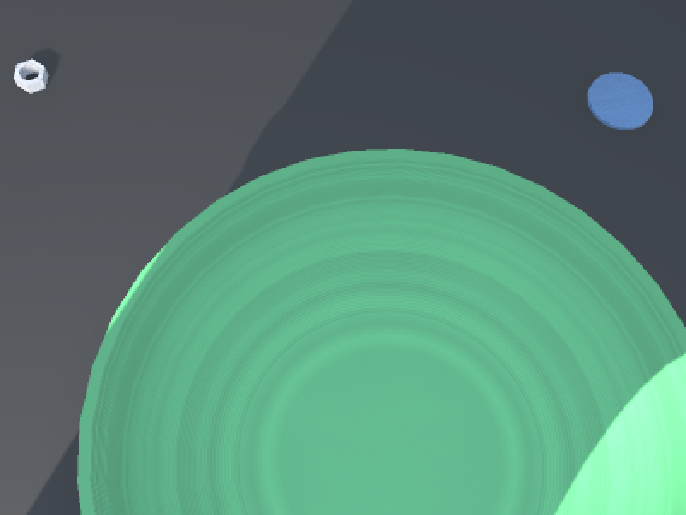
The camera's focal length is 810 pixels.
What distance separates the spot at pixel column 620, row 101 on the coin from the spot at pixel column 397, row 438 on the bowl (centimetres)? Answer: 15.3
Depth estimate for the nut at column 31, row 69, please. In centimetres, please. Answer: 29
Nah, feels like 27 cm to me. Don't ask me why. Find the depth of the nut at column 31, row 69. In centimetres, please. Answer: 29
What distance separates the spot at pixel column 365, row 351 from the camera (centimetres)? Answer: 25.3
